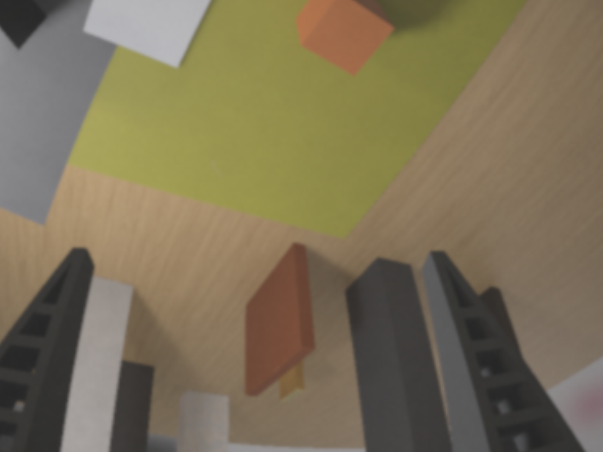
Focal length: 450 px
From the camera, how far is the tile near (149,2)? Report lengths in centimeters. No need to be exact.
Approximately 27 cm
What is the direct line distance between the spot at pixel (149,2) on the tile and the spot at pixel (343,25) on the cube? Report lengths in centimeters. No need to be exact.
Approximately 13 cm
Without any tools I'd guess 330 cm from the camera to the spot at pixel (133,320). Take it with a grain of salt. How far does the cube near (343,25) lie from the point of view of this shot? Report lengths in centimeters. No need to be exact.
Approximately 25 cm
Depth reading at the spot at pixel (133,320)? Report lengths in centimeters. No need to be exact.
Approximately 216 cm
